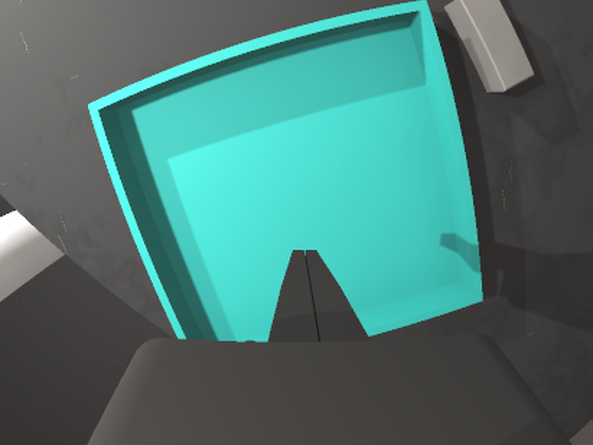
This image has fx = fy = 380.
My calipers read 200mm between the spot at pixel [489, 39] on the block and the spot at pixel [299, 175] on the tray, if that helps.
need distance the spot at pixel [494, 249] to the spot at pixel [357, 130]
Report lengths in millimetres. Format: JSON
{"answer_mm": 184}
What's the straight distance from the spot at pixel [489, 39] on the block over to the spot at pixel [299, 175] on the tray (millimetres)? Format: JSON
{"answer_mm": 200}
